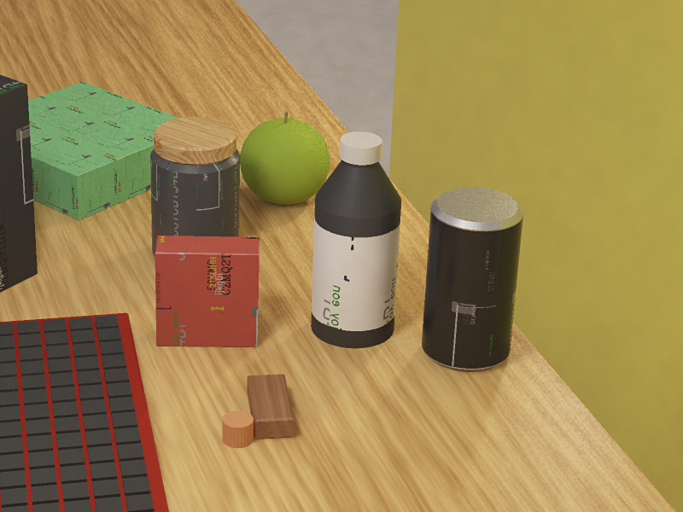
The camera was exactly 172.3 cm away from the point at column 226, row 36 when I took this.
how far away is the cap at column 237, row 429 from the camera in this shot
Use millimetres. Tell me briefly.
Depth: 1053 mm.
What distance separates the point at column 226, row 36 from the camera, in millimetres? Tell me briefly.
That's 1723 mm.
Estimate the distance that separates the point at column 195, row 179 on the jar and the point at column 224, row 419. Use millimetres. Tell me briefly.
It comes to 230 mm.
